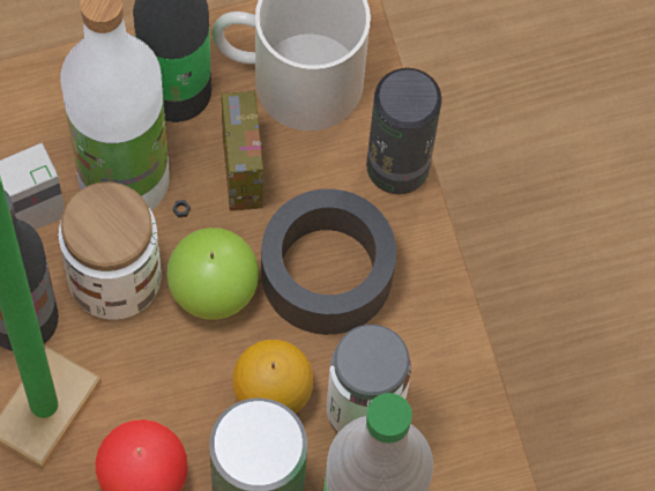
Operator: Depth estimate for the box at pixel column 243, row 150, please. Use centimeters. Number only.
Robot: 181
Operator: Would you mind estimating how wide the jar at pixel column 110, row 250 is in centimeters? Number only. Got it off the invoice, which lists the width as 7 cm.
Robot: 7
